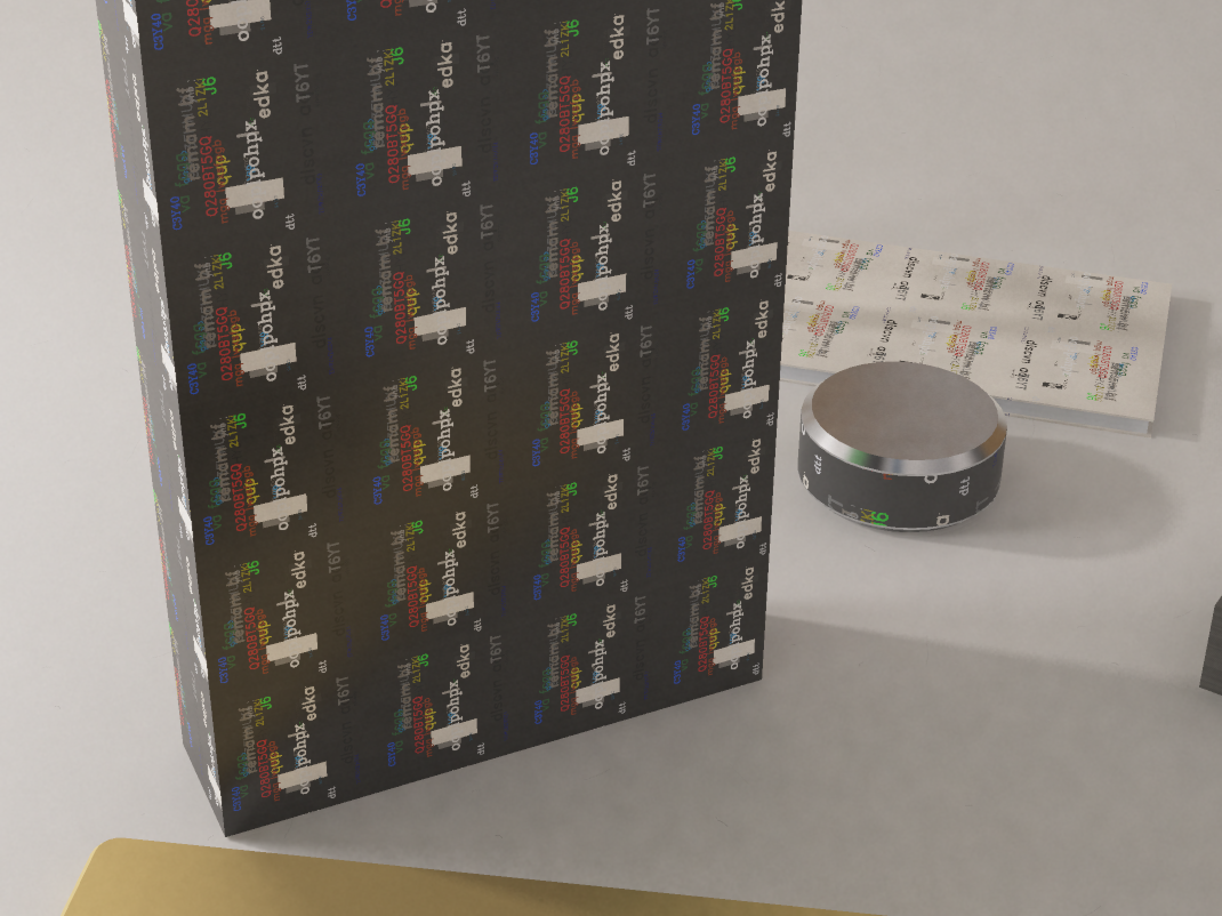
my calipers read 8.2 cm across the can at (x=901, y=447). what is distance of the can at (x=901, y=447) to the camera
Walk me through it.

Actual size ≈ 8.2 cm (as stated)
Edge pixels: (800, 440), (1003, 453)
Size in the image = √((1003 - 800)² + (453 - 440)²) = 203 px
Focal length ≈ 2220 px
Distance = focal length · actual size / size in the image = 2220 · 8.2 / 203 = 89.7 cm
